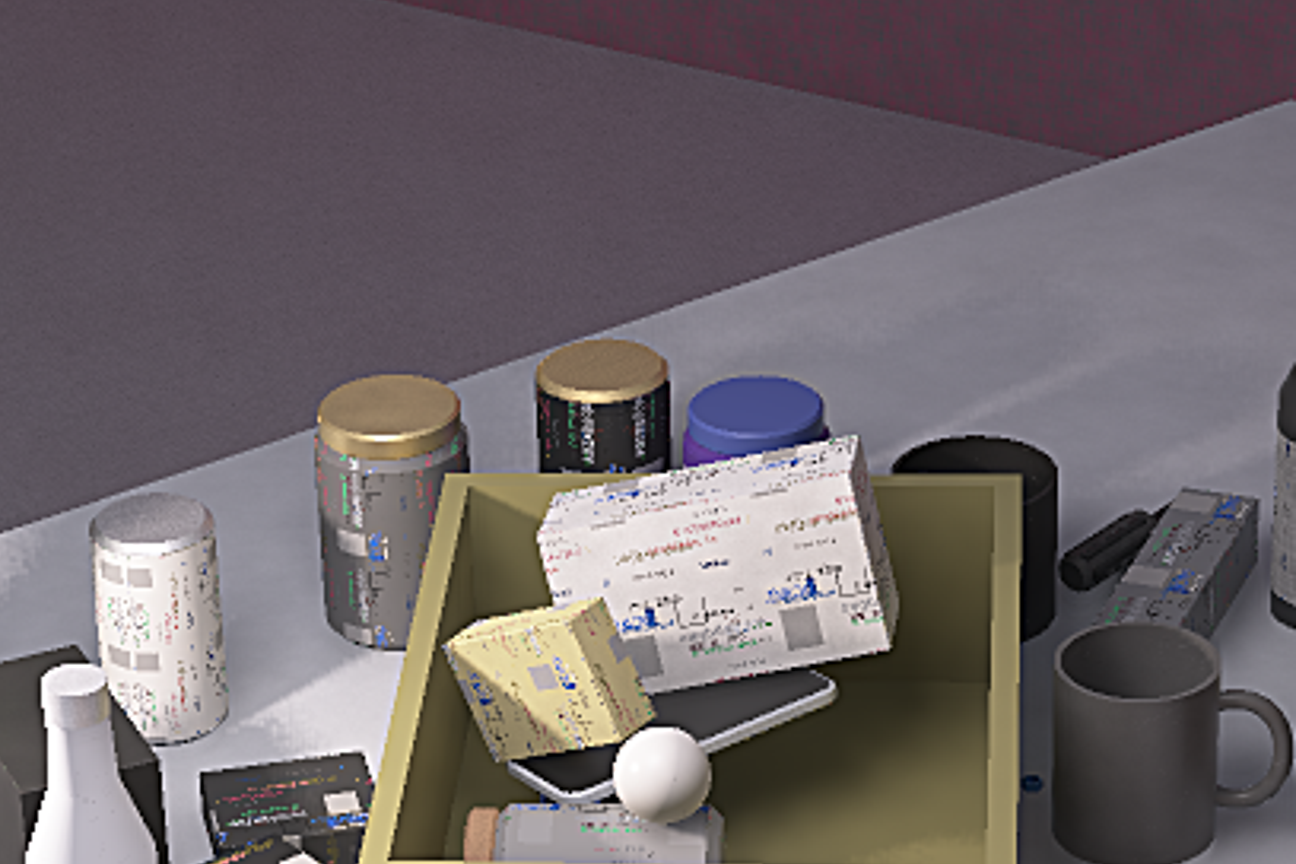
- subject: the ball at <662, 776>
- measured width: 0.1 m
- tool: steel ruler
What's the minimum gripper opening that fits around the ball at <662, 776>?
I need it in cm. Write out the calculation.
Actual size ~ 10.0 cm (your figure)
No estimate is needed, so the answer is 10.0 cm.
